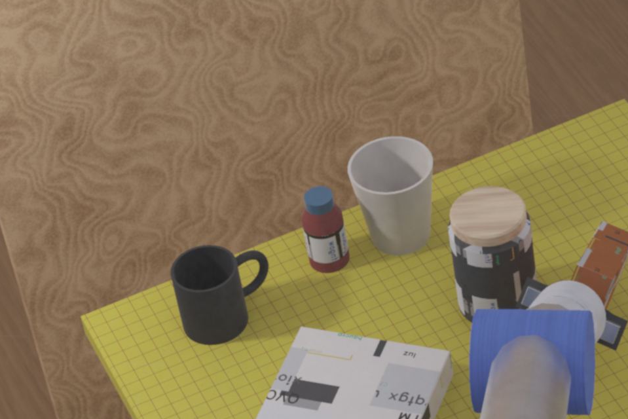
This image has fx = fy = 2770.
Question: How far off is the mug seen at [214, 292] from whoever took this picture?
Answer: The mug seen at [214, 292] is at a depth of 2.8 metres.

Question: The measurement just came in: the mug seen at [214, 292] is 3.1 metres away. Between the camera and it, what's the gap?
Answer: The distance between the lens and the mug seen at [214, 292] is 3.1 metres.

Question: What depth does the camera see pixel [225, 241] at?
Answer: The distance between the lens and pixel [225, 241] is 3.69 metres.

